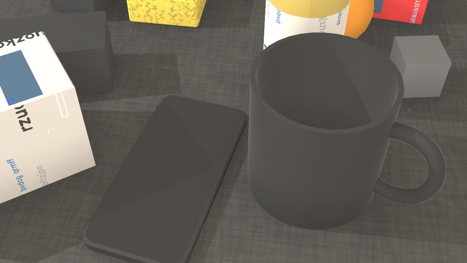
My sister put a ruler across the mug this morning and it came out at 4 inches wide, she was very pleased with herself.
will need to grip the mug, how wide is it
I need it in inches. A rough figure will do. 4 inches.
